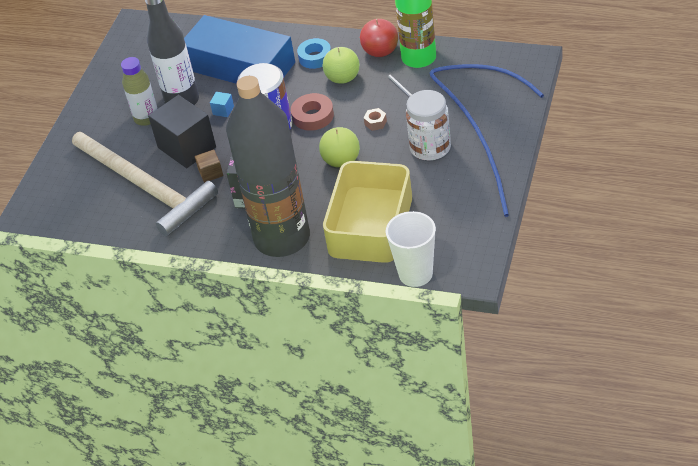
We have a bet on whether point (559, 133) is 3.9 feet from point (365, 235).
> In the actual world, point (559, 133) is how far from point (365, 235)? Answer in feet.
about 4.9 feet
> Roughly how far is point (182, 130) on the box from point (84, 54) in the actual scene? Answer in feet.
about 5.6 feet
